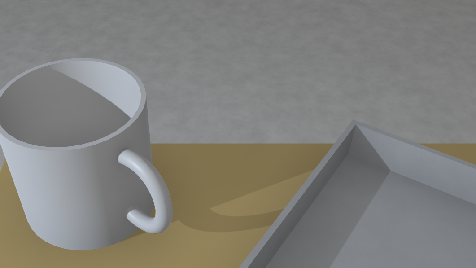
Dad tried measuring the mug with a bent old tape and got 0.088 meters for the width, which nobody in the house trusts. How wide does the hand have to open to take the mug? 0.084 meters
